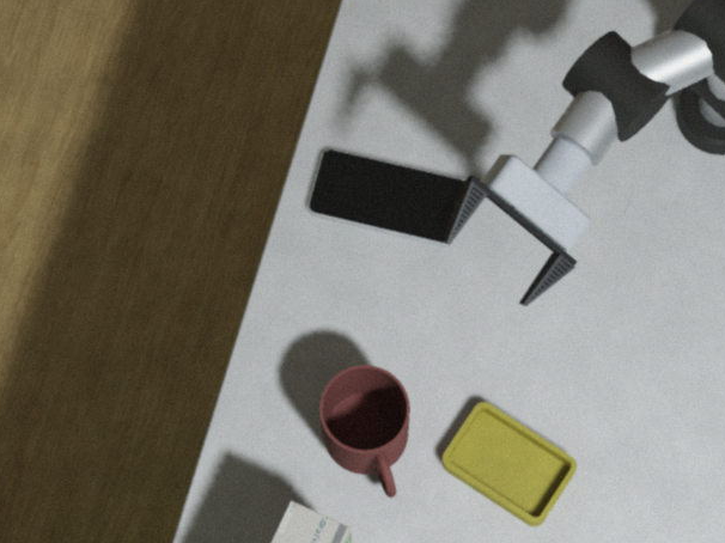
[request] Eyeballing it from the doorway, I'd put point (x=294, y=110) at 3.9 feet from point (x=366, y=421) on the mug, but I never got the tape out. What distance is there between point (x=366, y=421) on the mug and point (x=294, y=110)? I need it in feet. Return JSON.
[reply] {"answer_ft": 2.8}
